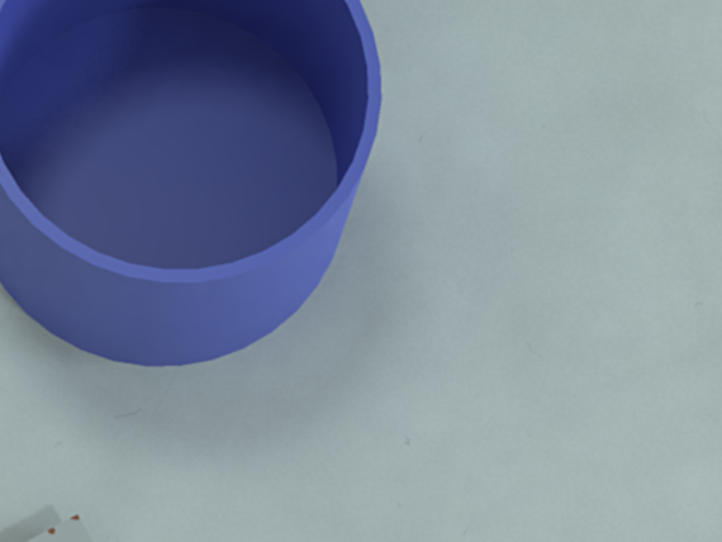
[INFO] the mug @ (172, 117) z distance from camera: 1038mm.
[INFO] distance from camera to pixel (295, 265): 972mm.
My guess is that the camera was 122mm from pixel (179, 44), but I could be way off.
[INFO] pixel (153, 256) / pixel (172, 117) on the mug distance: 35mm.
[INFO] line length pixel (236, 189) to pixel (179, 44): 39mm.
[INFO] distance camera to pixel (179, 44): 1042mm.
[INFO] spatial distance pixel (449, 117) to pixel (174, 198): 71mm.
